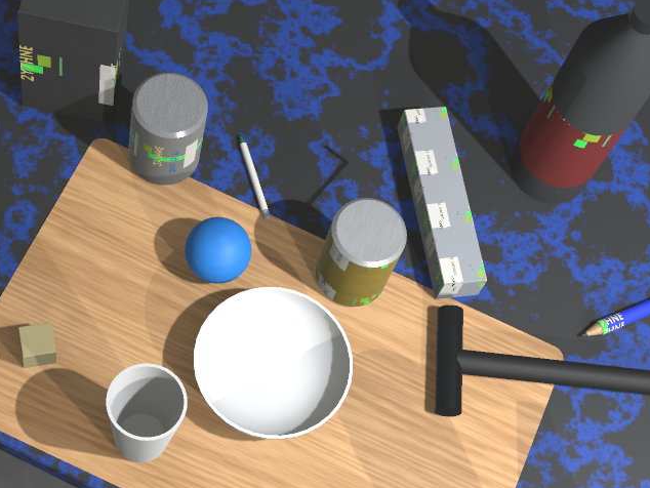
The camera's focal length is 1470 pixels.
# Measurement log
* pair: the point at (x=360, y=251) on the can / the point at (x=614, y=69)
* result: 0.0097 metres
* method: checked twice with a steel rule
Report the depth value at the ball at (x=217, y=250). 1.43 metres
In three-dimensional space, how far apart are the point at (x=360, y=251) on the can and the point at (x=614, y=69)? I think there's been a mix-up: it looks like 0.29 metres, not 0.0097 metres.
